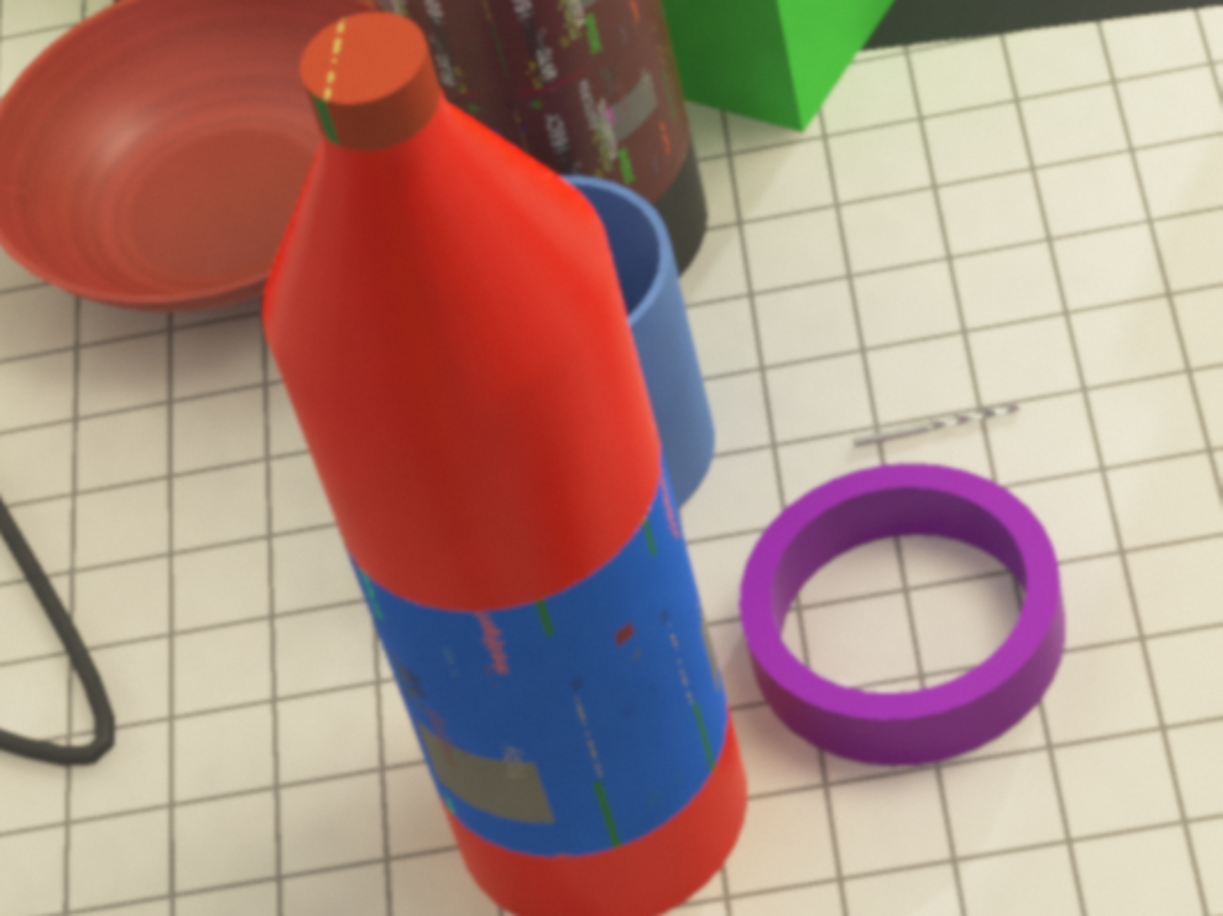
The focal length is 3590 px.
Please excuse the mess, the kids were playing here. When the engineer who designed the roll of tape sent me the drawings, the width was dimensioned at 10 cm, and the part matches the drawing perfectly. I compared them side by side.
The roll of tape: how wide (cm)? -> 10 cm
